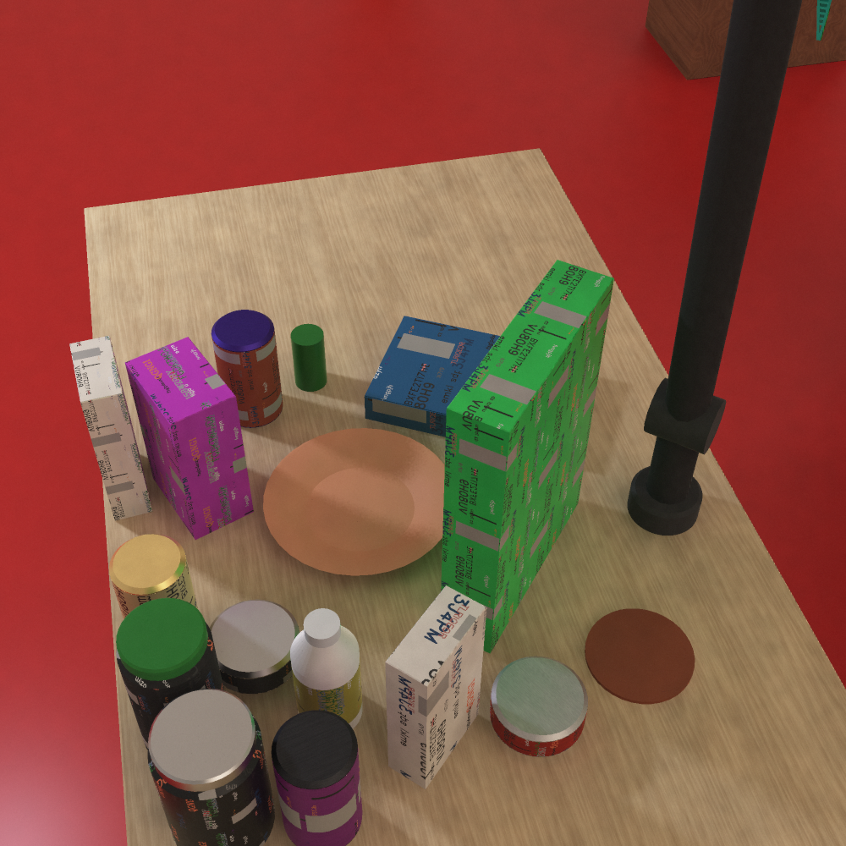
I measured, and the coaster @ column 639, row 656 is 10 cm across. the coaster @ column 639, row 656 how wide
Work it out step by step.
True span = 10.0 cm (your figure)
There's nothing to calculate: the width is 10.0 cm.
